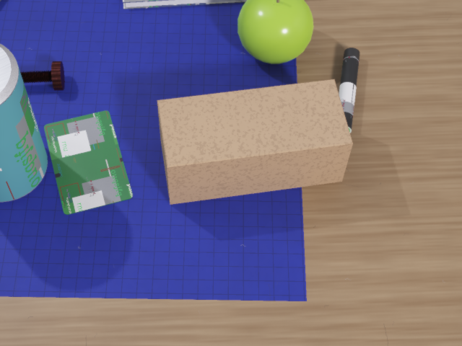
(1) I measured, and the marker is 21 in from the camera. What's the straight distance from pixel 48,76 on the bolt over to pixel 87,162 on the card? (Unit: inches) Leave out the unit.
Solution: 3
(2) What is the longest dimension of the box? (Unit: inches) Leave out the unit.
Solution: 4
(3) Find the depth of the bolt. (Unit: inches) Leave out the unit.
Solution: 21
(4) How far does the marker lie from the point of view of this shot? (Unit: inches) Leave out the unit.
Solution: 21
